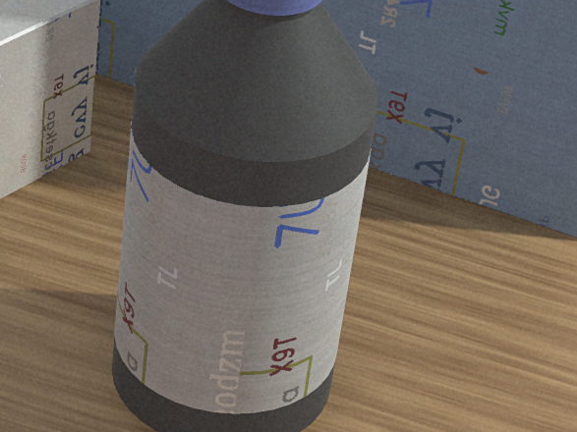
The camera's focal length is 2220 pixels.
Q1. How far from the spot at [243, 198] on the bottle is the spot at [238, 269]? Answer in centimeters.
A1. 2.5 centimeters

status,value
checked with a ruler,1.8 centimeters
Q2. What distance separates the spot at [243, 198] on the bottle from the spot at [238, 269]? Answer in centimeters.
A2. 1.8 centimeters

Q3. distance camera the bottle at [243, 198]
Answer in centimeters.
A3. 43.5 centimeters

